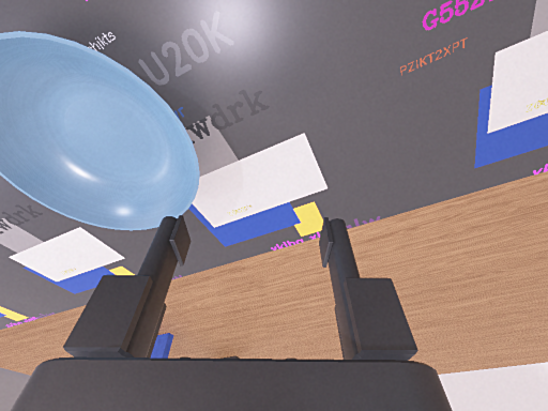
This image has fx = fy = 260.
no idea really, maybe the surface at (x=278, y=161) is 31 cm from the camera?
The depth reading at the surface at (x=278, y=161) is 26.5 cm.
